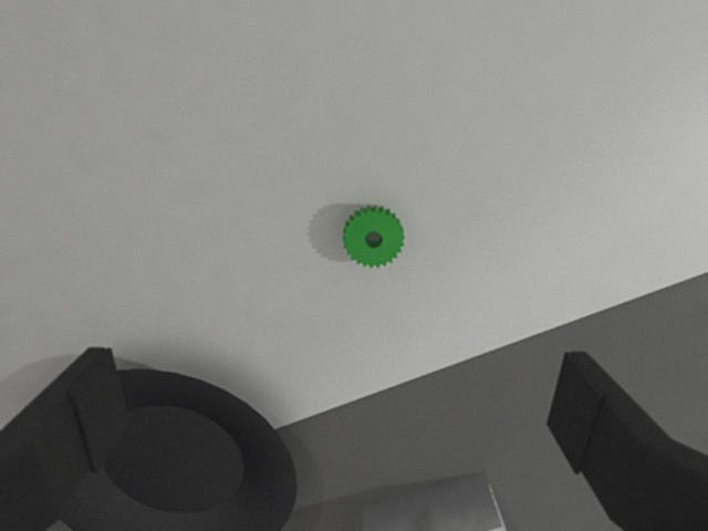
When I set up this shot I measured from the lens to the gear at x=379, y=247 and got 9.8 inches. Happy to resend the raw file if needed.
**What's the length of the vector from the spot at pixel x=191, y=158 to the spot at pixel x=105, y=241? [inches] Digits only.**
3

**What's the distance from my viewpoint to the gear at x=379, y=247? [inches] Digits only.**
9.8

